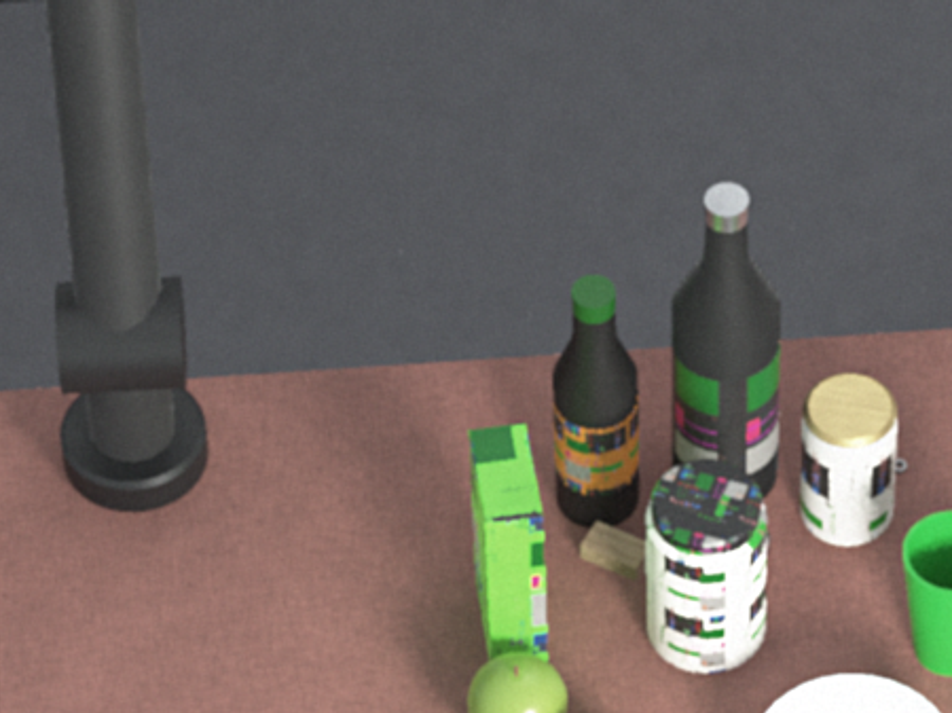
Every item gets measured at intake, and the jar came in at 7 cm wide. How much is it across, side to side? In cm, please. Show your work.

True size = 7.0 cm (as stated)
Answer: 7.0 cm
